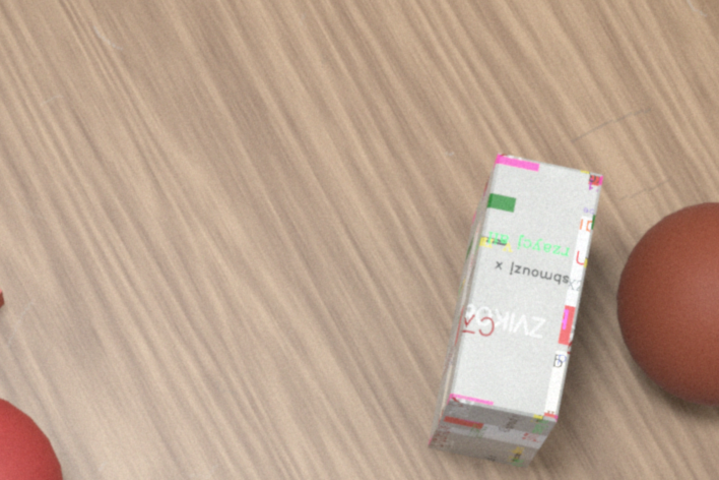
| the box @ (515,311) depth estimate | 0.941 m |
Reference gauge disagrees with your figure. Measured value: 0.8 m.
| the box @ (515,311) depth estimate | 0.8 m |
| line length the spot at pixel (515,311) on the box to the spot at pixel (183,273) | 0.103 m |
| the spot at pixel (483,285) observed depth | 0.801 m |
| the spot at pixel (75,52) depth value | 0.878 m |
